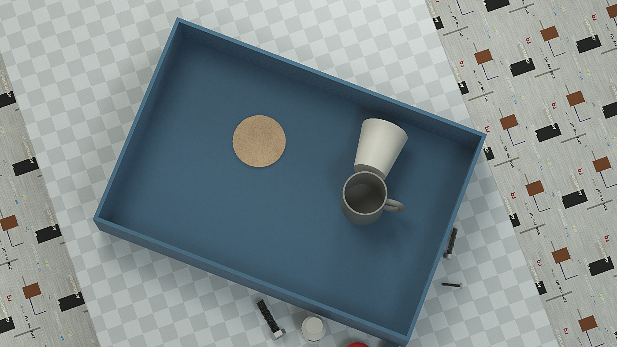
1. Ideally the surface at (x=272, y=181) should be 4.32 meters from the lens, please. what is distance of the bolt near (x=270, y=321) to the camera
It's about 3.32 meters away.
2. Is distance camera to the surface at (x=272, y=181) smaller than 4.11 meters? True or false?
true
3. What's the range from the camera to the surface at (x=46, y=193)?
4.13 meters from the camera.
